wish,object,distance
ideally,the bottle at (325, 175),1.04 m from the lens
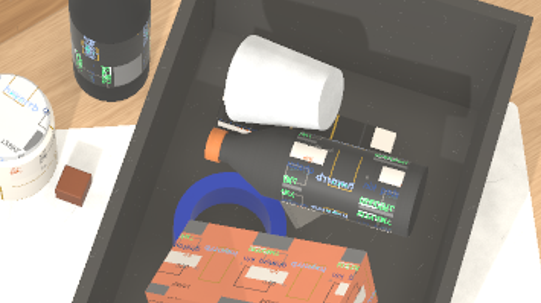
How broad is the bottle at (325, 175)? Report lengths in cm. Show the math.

Distance ≈ 185.7 cm
Opposite edges: (304, 208), (323, 138)
Size in the image = sqrt((323 - 304)^2 + (208 - 138)^2) = 73 px
Focal length ≈ 2070 px
Physical size = distance * size in the image / focal length = 185.7 * 73 / 2070 = 6.5 cm
